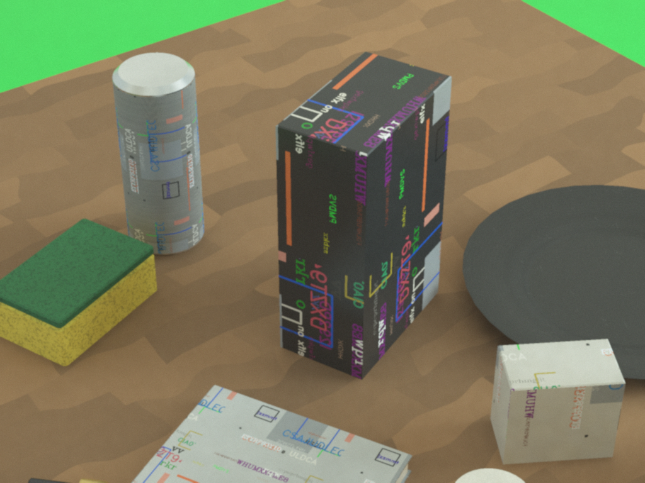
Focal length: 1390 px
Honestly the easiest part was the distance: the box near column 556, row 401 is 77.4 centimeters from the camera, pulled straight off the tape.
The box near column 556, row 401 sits 77.4 centimeters from the camera.
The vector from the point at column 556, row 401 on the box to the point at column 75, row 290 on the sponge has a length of 30.5 centimeters.
